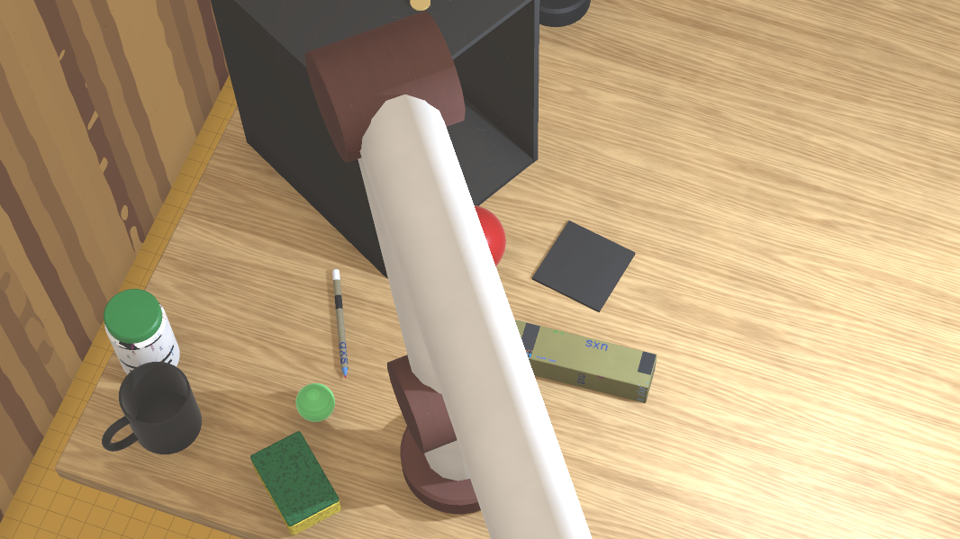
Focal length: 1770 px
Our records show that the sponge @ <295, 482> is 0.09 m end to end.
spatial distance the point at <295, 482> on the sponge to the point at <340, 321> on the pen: 0.19 m
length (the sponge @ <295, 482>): 0.09 m
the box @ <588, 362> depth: 1.78 m
